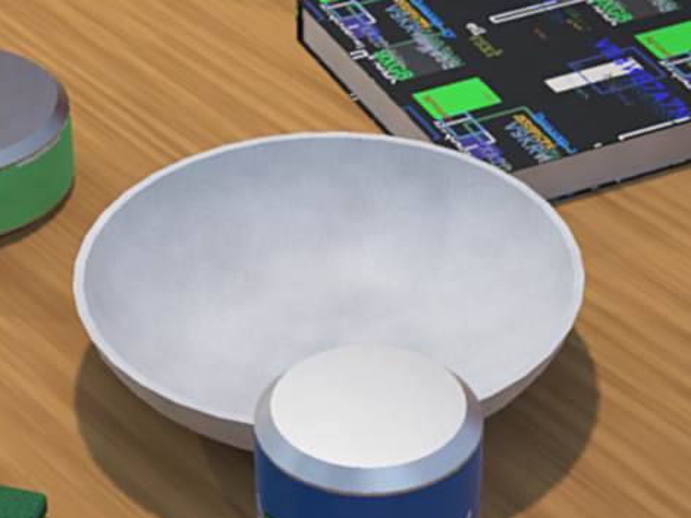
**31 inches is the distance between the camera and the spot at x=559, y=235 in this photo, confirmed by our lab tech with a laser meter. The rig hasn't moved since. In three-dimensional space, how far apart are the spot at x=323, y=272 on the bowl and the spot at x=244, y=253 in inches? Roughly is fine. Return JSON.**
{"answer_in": 1}

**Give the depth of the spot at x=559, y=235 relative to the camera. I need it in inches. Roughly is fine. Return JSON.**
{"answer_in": 31}

